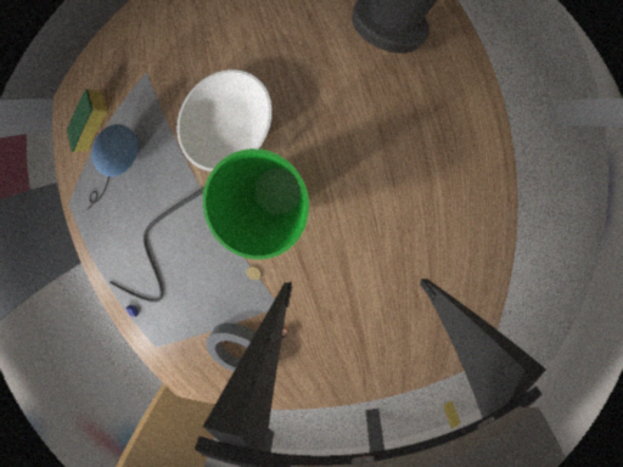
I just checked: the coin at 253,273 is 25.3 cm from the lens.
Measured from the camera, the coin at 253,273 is 25.3 cm away.
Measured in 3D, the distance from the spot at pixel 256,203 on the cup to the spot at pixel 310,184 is 6.2 cm.
